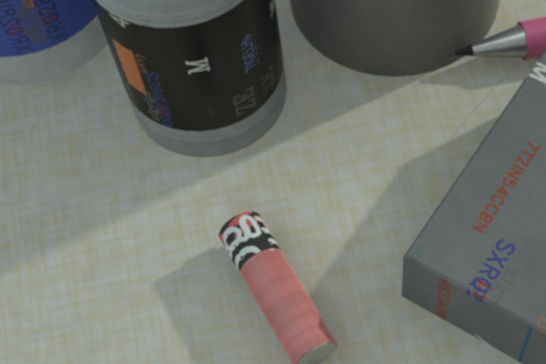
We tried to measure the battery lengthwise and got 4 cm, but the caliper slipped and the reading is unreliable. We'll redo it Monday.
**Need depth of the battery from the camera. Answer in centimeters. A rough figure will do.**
Around 29 cm.

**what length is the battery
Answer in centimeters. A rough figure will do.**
close to 5 cm

